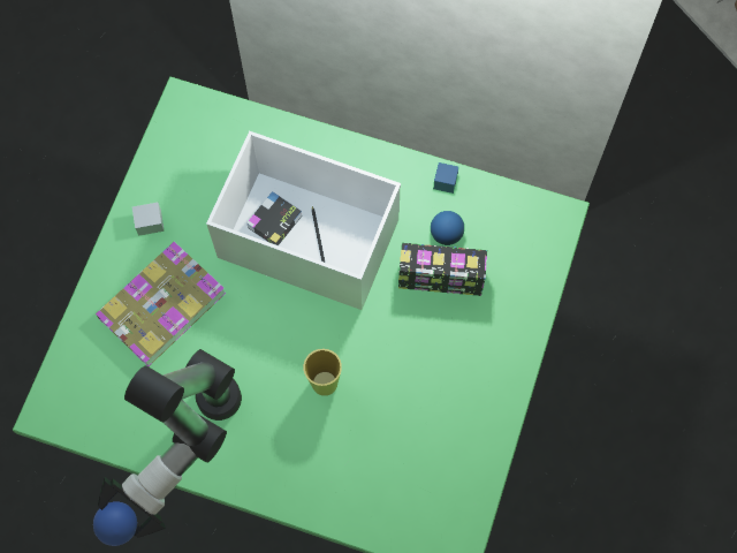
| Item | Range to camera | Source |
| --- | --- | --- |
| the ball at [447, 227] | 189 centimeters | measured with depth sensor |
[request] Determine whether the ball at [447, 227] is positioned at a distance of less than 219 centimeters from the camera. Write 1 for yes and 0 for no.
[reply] 1
